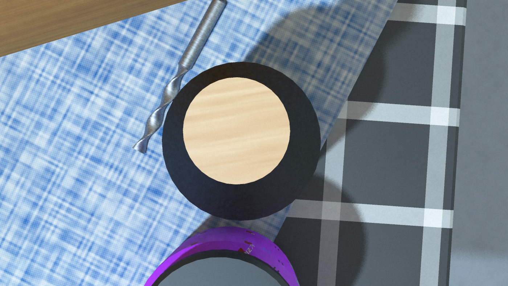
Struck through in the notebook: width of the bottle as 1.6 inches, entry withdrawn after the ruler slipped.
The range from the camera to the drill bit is 19.5 inches.
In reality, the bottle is 2.3 inches wide.
